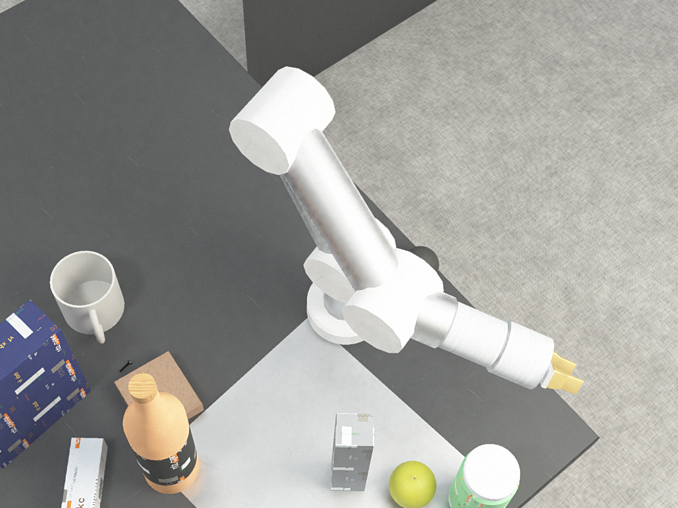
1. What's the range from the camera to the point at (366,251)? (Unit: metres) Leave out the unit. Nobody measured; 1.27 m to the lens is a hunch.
1.19
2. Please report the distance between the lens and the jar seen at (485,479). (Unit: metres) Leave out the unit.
1.26
